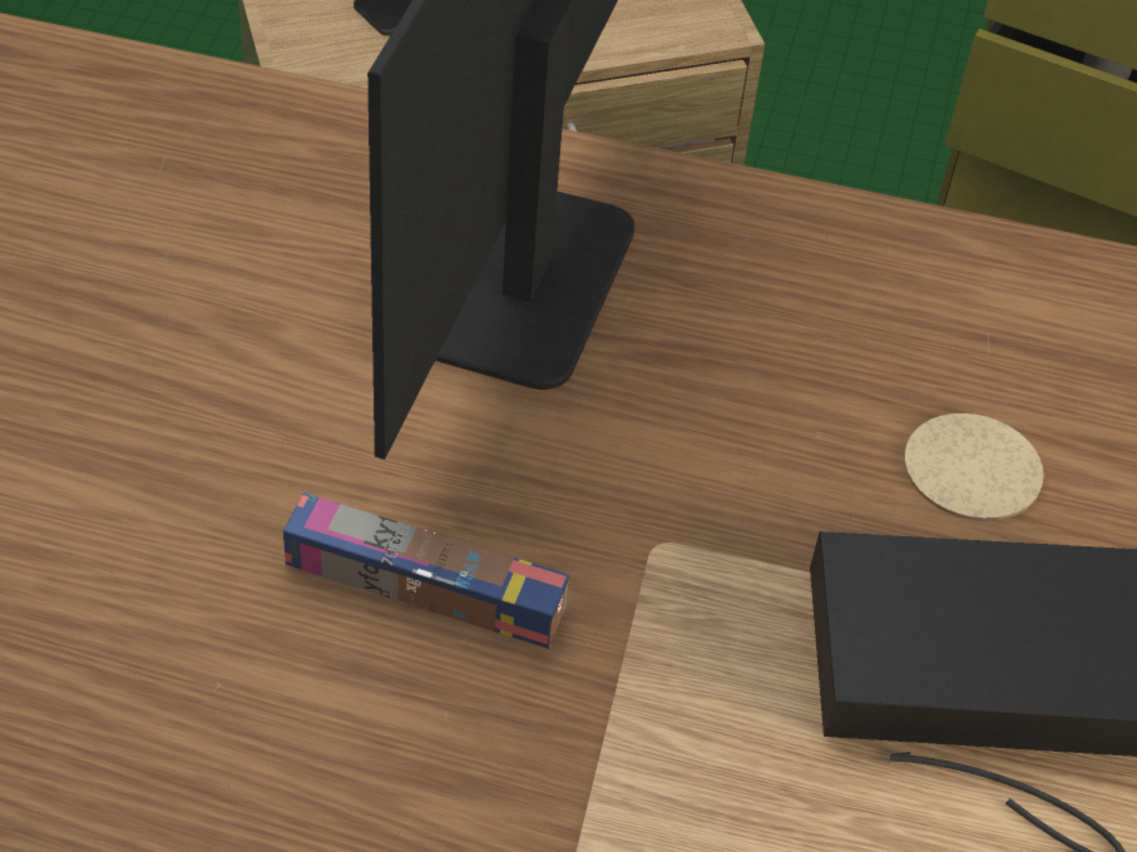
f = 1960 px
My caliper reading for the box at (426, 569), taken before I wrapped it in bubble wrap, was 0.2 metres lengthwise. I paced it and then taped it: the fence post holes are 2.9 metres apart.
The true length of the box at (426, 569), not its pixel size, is 0.2 metres.
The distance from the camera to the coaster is 1.43 metres.
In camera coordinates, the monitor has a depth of 1.39 metres.
